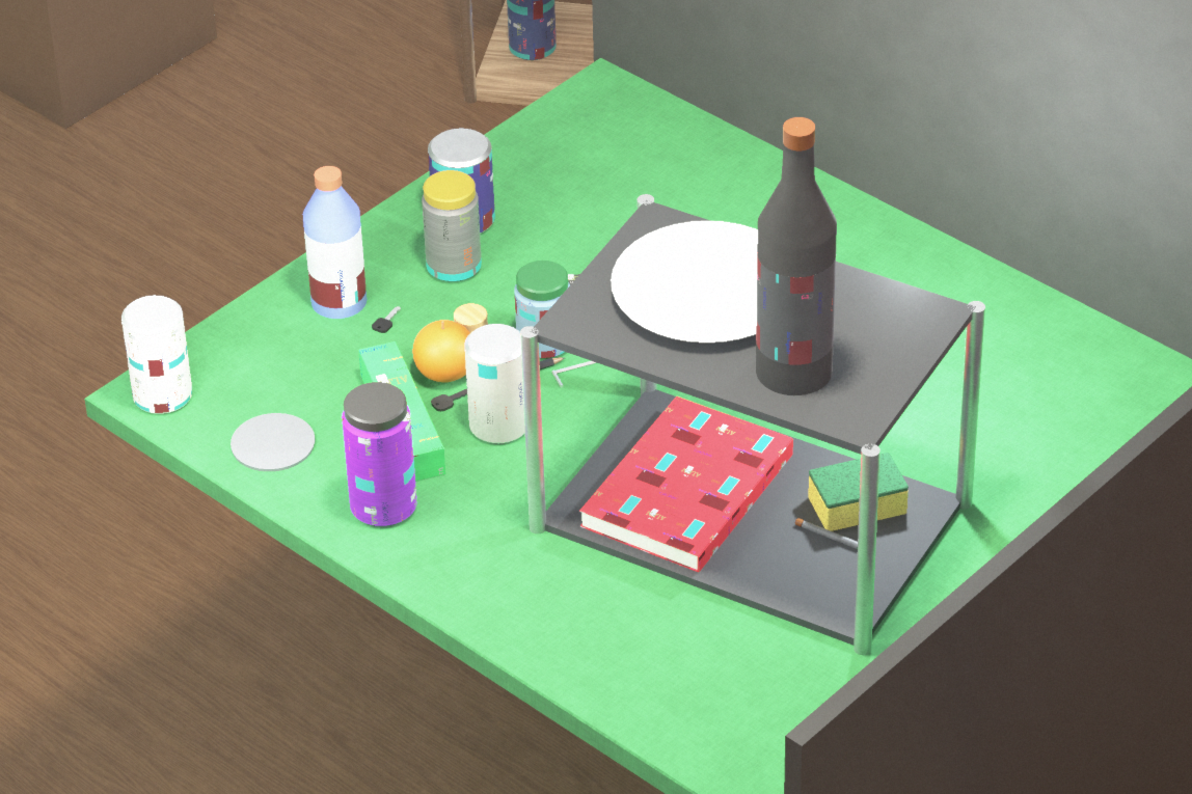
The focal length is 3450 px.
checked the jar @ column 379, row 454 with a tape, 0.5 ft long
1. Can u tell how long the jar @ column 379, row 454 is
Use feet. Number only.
0.5
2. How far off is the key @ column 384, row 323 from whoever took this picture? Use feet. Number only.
12.3
